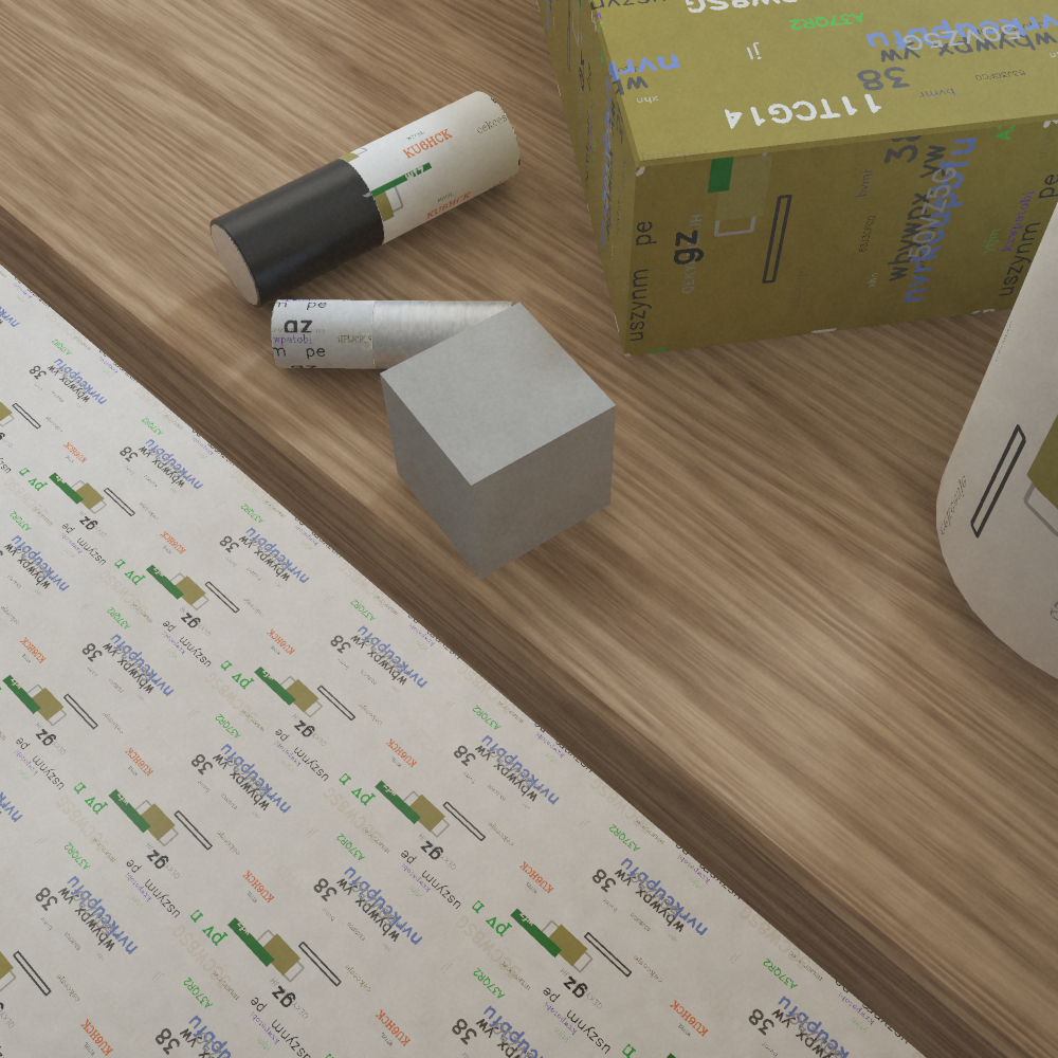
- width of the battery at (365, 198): 2 centimetres
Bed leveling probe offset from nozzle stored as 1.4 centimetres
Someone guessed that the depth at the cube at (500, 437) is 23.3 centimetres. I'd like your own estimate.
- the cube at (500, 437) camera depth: 22.4 centimetres
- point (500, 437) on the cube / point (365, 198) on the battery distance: 8.3 centimetres
